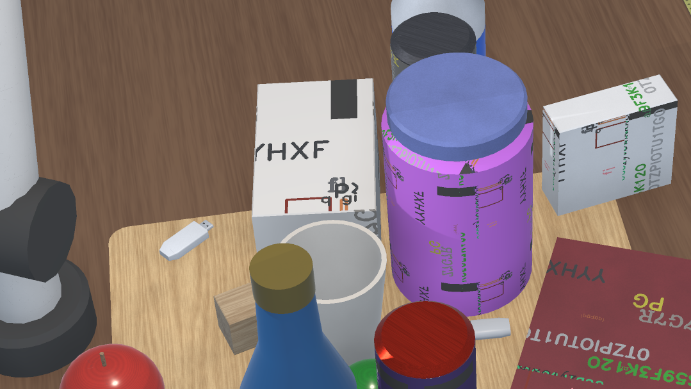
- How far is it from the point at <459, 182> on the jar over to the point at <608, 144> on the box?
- 6.1 inches
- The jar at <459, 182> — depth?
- 41.1 inches
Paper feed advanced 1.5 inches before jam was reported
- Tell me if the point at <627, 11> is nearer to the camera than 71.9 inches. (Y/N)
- Y
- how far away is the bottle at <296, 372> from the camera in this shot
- 34.8 inches
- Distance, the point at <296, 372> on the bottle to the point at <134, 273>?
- 12.5 inches
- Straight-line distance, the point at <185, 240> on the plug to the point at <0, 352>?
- 5.9 inches
